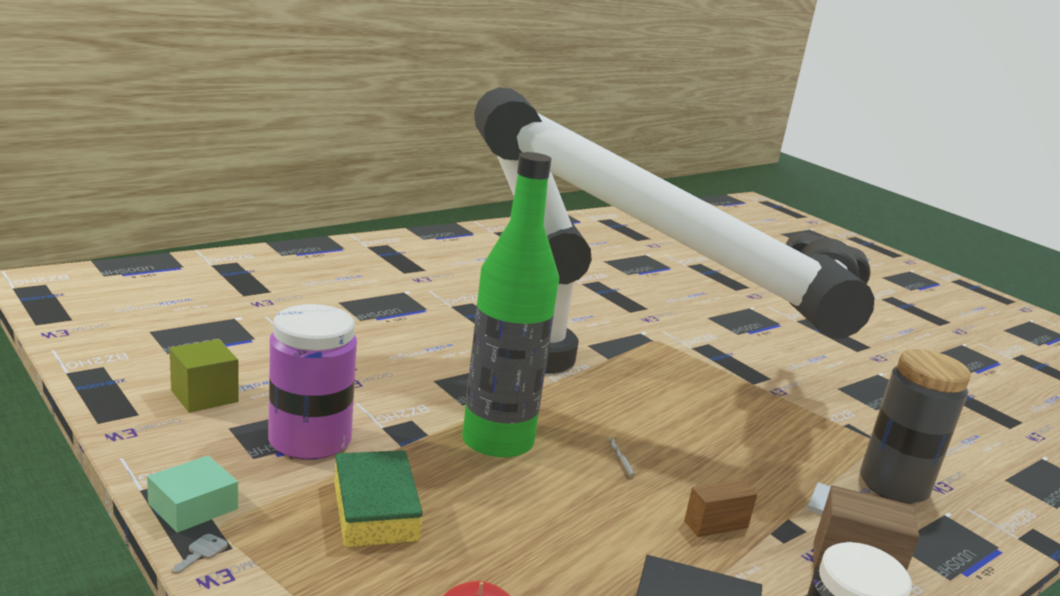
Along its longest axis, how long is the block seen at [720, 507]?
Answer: 67 mm
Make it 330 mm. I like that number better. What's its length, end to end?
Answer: 67 mm
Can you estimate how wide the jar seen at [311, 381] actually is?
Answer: 76 mm
